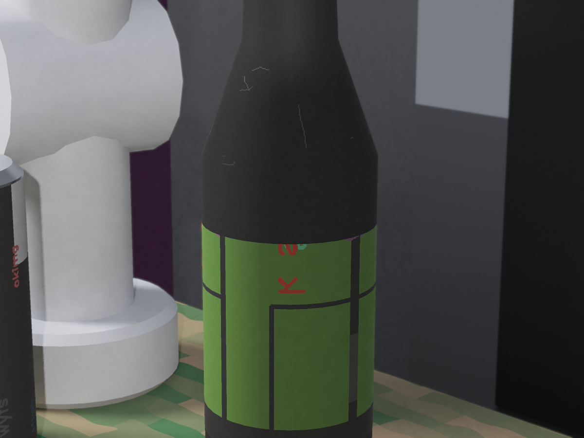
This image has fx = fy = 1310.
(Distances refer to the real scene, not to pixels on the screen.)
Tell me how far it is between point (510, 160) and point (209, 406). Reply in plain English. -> I'd say 2.098 metres.
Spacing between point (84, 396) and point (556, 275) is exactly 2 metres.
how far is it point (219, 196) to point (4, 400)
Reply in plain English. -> Straight line: 0.139 metres.
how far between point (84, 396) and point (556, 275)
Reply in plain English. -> It comes to 2 metres.
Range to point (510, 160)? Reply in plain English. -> That's 2.513 metres.
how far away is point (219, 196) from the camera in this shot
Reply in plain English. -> 0.429 metres from the camera.
